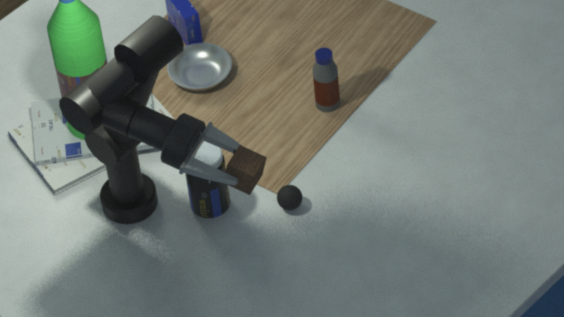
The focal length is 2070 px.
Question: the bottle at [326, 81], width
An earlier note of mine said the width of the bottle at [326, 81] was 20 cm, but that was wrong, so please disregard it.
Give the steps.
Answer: Distance ≈ 353.3 cm
Endpoints: (314, 81), (338, 79)
Size in the image = √((338 - 314)² + (81 - 79)²) = 24 px
Real size = distance · size in the image / focal length = 353.3 · 24 / 2070 = 4.1 cm
